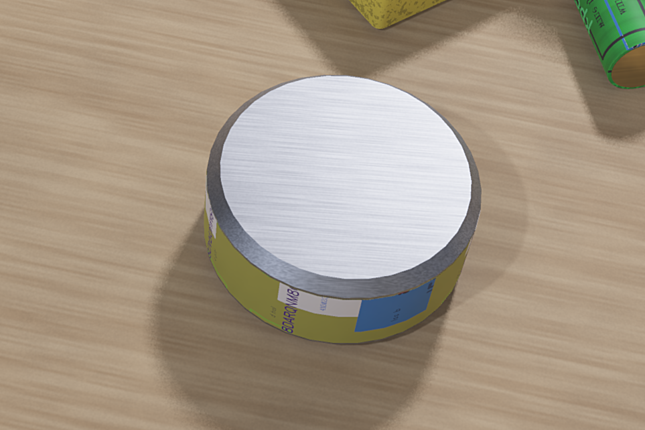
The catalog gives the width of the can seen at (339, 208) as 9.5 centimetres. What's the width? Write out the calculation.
Physical span ≈ 9.5 cm (your figure)
Answer: 9.5 cm
